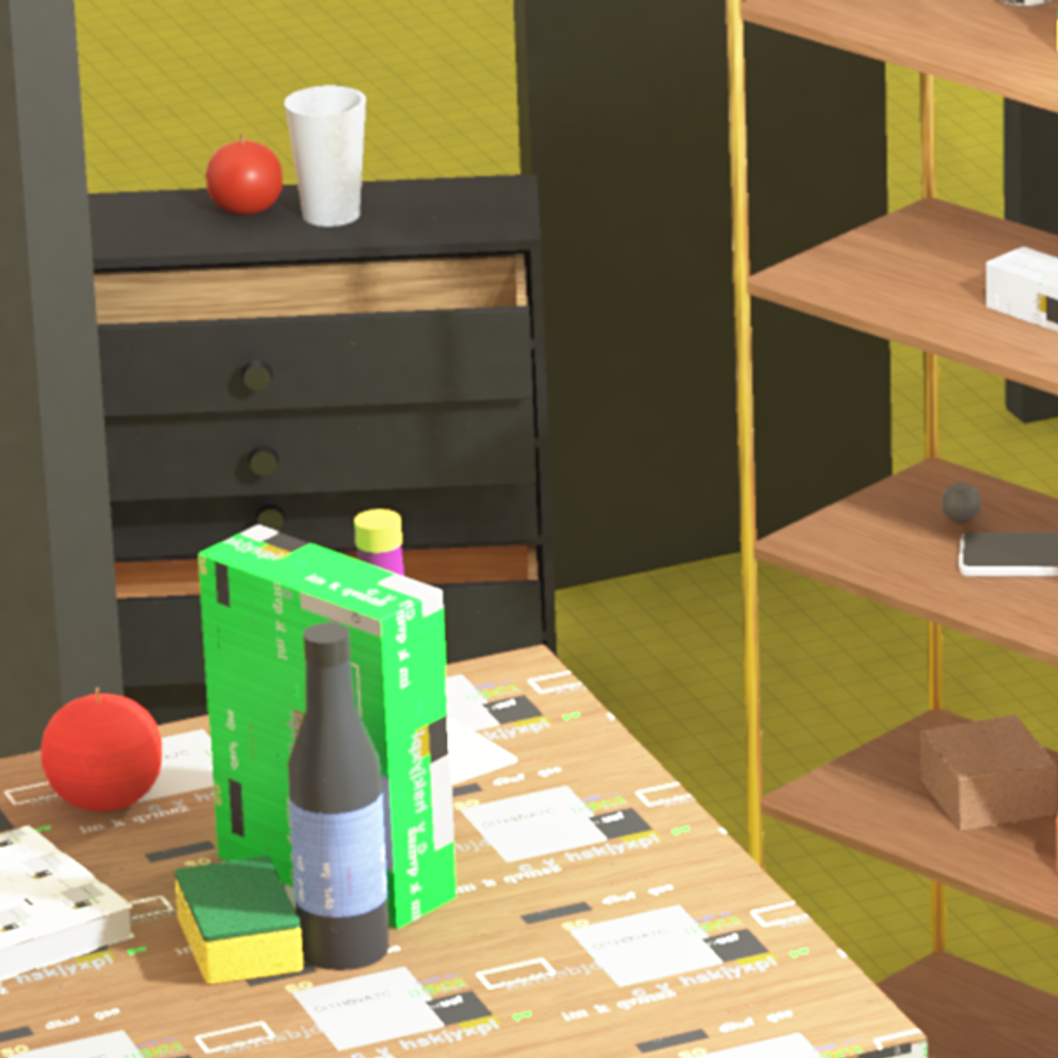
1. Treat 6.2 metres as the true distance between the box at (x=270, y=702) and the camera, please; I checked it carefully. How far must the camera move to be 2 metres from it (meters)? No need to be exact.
4.2 metres
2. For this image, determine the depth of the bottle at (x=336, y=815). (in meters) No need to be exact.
6.1 metres
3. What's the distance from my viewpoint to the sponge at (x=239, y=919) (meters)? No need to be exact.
6.1 metres
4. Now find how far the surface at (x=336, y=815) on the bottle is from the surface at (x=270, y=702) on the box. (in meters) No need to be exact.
0.2 metres
